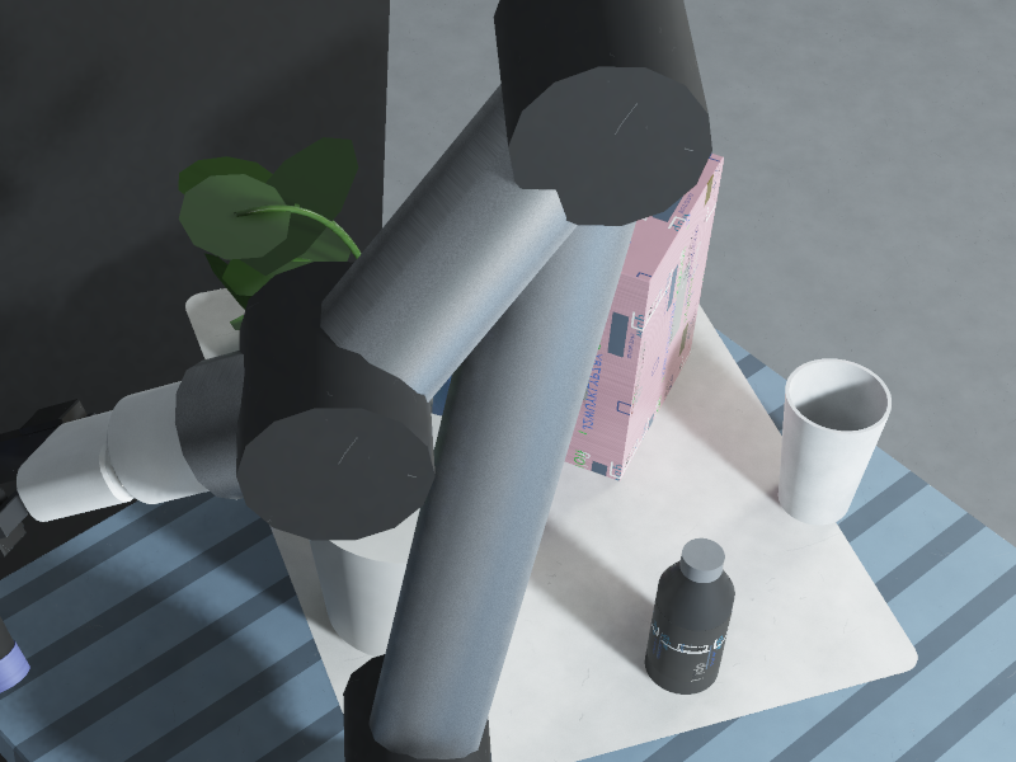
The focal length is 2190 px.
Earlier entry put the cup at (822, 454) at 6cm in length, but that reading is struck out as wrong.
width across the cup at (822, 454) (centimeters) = 7
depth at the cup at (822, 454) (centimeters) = 164
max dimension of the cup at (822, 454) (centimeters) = 13
